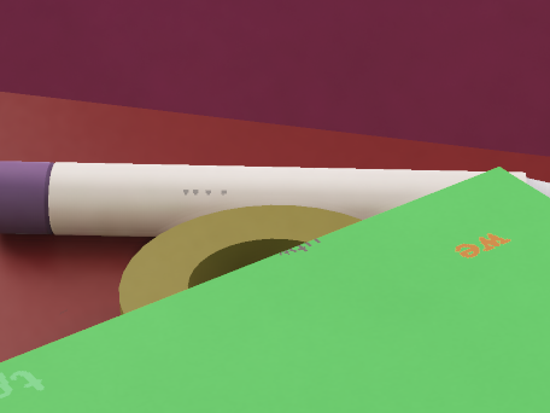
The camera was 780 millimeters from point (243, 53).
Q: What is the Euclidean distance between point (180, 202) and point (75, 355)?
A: 194 millimeters.
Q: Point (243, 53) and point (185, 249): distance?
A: 397 millimeters.
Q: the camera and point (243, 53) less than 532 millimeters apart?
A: No.
